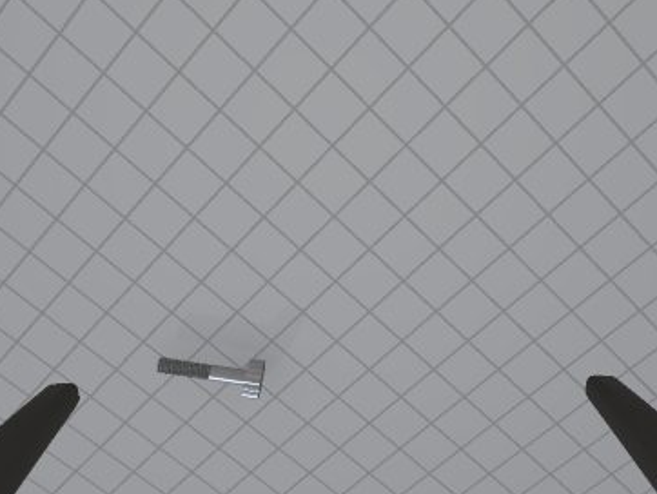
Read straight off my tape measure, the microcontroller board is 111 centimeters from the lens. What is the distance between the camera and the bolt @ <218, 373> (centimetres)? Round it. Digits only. 16
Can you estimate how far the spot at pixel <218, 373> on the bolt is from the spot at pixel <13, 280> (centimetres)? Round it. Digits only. 7
